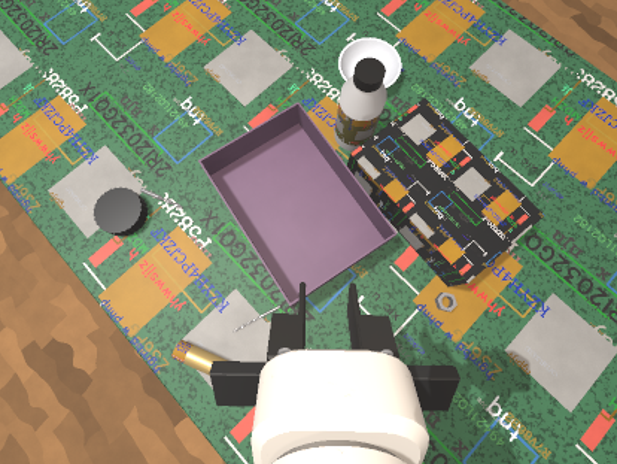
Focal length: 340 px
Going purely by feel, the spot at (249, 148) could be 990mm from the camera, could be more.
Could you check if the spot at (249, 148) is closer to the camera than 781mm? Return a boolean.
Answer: true
